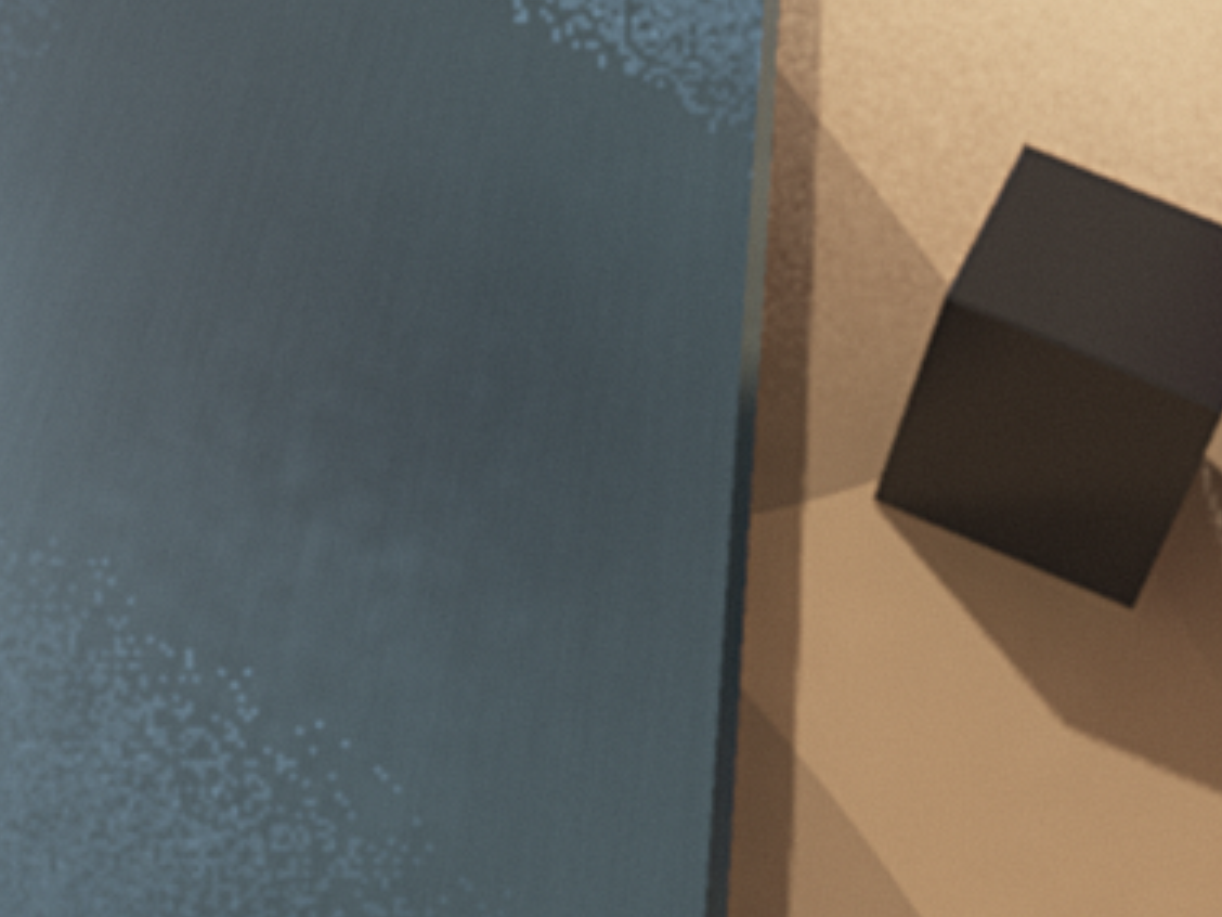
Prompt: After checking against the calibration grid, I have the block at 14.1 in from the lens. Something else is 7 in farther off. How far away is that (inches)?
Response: 21.1

